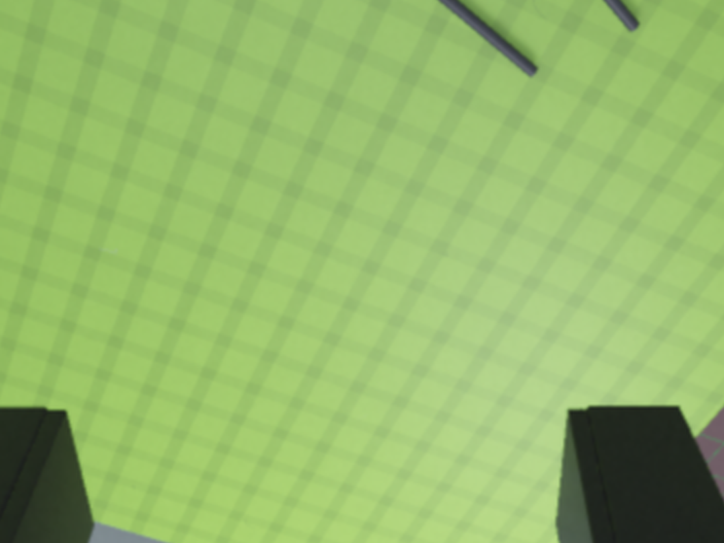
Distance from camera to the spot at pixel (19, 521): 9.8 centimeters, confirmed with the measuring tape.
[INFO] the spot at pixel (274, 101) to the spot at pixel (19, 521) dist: 28.1 centimeters
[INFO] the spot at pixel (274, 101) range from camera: 36.7 centimeters
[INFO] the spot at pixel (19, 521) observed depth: 9.8 centimeters
